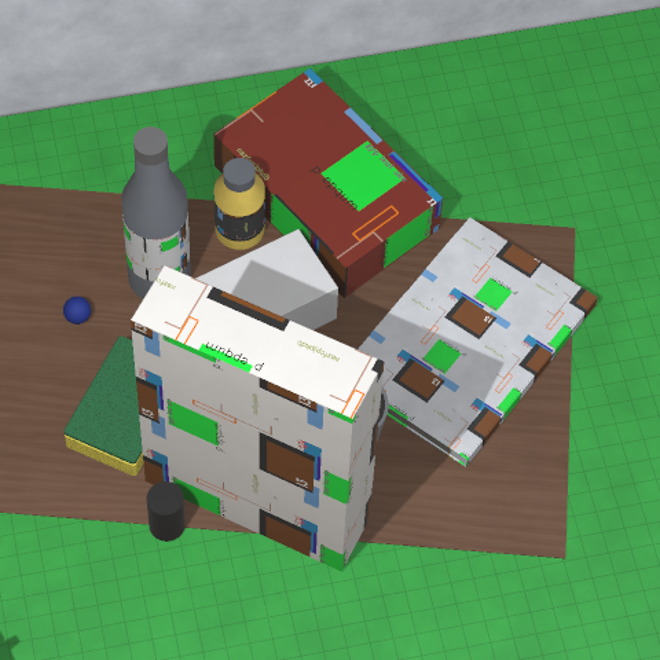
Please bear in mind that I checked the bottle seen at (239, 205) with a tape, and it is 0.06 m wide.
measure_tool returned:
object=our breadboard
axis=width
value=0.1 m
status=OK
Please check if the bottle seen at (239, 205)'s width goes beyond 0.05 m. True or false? true
